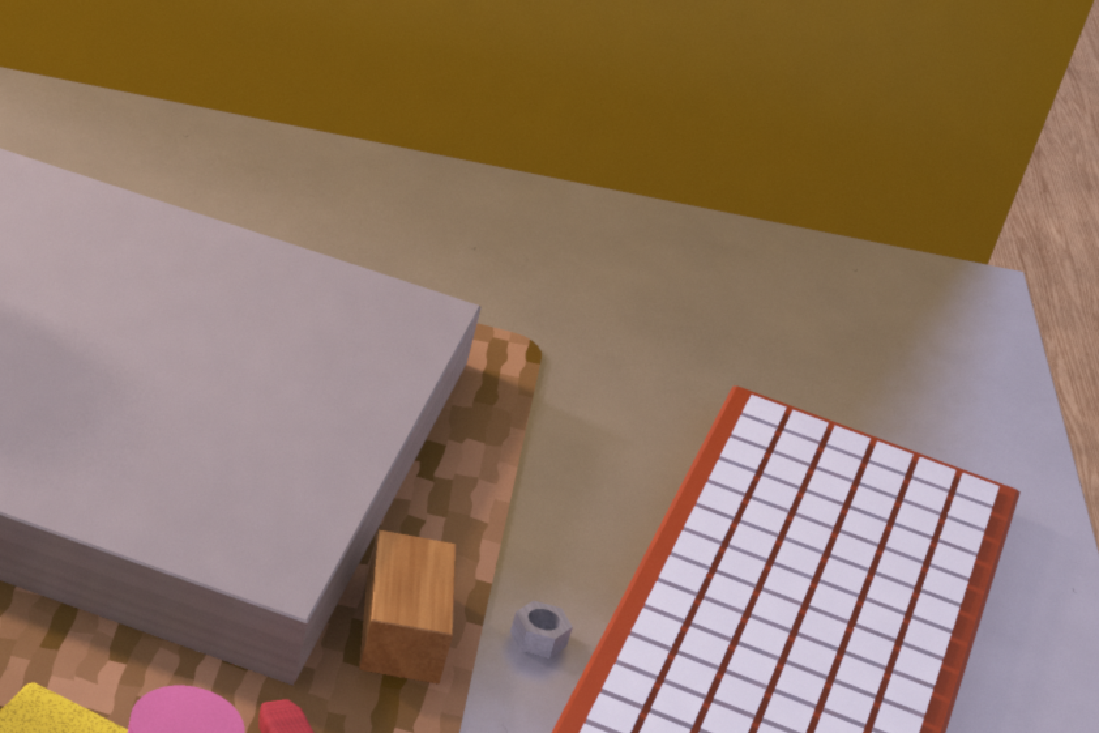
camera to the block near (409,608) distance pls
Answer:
891 millimetres
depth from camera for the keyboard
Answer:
913 millimetres
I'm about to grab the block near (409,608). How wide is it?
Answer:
32 millimetres
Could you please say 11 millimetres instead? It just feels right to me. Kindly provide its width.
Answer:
32 millimetres
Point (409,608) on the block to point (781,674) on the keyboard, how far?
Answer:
144 millimetres
